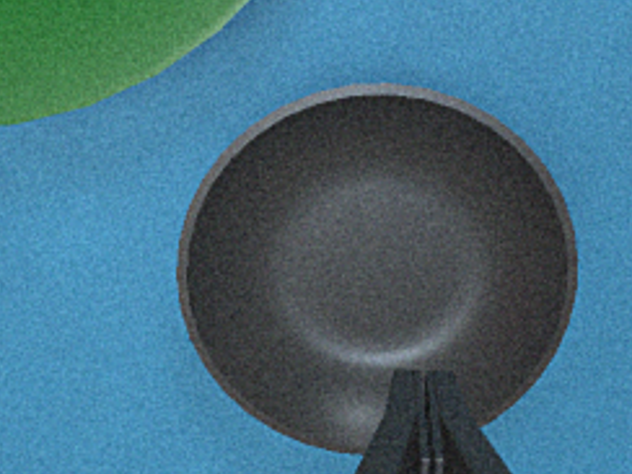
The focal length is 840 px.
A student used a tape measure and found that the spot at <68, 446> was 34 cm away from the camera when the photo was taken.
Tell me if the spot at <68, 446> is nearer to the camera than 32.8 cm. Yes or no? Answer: no
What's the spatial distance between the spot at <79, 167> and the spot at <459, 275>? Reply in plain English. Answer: A string stretched from the spot at <79, 167> to the spot at <459, 275> would measure 14 cm.
